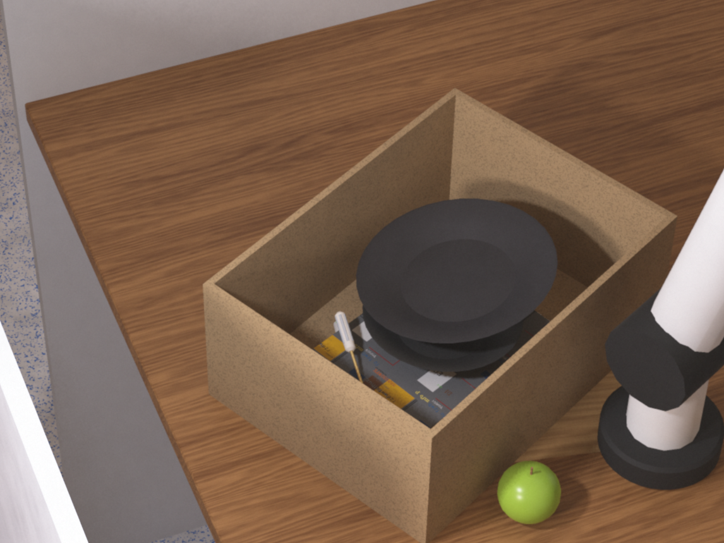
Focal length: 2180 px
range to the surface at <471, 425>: 2.12 m
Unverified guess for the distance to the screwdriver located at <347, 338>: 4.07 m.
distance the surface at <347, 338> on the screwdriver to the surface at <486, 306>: 0.15 m
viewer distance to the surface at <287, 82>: 2.66 m
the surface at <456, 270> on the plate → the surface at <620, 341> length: 0.24 m
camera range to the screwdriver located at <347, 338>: 2.25 m
